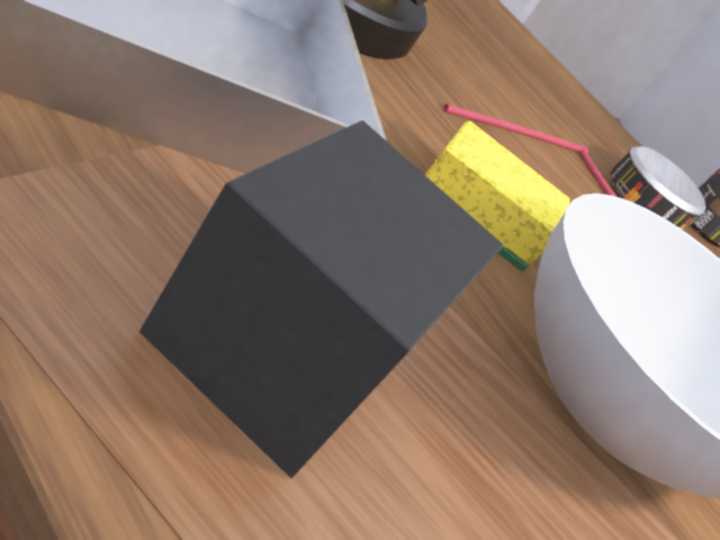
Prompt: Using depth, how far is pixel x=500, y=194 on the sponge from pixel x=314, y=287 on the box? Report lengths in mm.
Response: 259 mm

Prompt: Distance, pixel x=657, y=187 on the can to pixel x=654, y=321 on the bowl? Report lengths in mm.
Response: 207 mm

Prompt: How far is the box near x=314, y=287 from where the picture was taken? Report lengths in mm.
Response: 267 mm

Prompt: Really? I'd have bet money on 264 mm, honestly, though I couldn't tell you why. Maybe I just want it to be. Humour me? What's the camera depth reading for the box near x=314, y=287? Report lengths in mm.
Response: 267 mm

